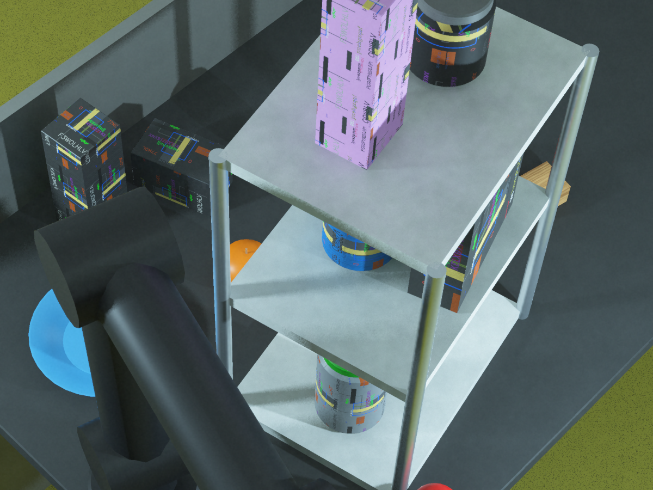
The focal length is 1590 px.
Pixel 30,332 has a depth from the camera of 204 centimetres.
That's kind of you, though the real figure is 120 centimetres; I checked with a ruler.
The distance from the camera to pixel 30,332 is 120 centimetres.
